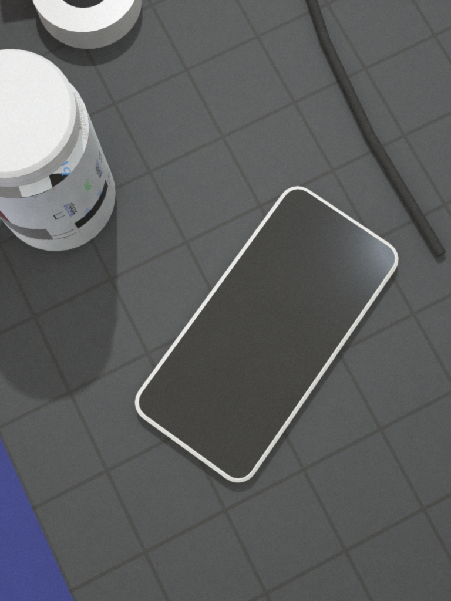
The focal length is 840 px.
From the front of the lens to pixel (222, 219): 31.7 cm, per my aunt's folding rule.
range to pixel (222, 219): 31.7 cm
